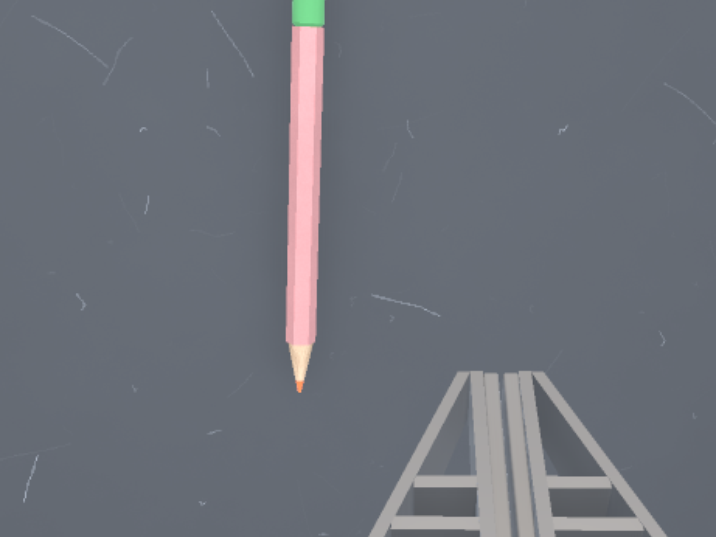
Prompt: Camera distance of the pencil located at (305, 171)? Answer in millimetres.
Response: 291 mm

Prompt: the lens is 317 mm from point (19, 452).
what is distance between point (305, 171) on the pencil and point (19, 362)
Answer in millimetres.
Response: 117 mm

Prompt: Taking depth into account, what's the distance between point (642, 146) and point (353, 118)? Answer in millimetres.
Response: 100 mm

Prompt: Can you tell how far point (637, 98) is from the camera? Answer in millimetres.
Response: 303 mm

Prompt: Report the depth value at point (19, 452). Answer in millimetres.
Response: 317 mm

